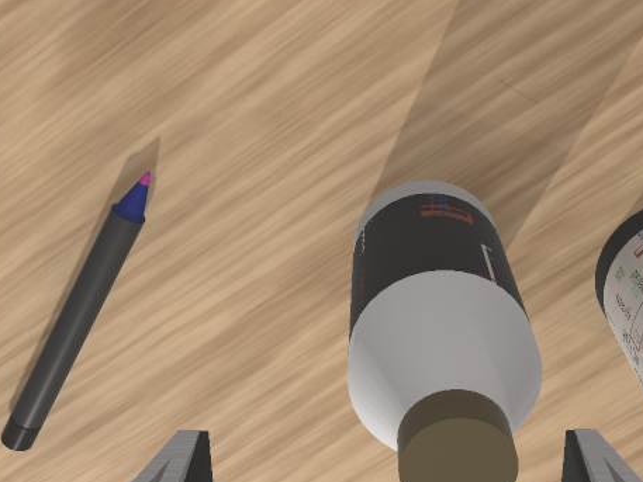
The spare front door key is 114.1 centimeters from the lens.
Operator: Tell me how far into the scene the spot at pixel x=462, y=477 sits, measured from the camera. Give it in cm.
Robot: Approximately 22.3 cm.
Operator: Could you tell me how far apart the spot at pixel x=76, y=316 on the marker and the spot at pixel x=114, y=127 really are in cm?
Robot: Approximately 7.5 cm.
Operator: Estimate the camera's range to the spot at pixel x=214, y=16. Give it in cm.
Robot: Approximately 32.1 cm.
